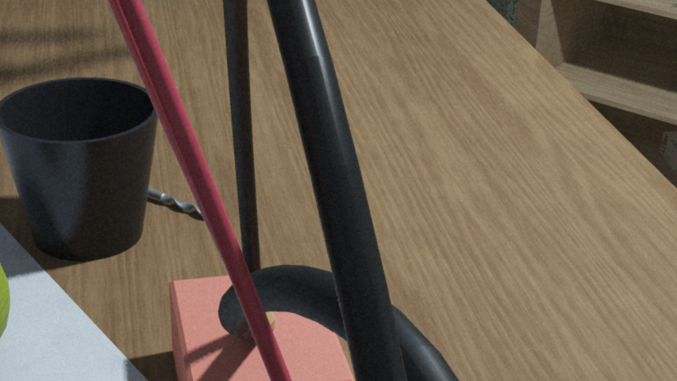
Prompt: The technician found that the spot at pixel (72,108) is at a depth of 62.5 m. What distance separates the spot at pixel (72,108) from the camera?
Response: 62.5 m can't be right. It looks like about 62.5 centimetres.

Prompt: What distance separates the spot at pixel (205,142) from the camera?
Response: 73.1 centimetres

